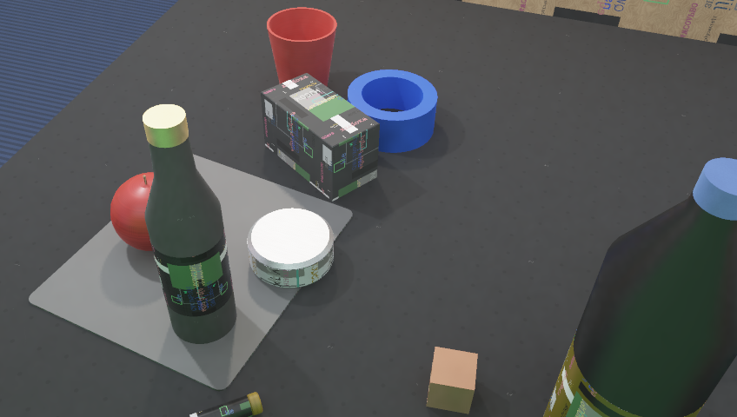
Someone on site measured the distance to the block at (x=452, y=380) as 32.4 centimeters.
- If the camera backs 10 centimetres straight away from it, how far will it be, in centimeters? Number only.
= 42.4
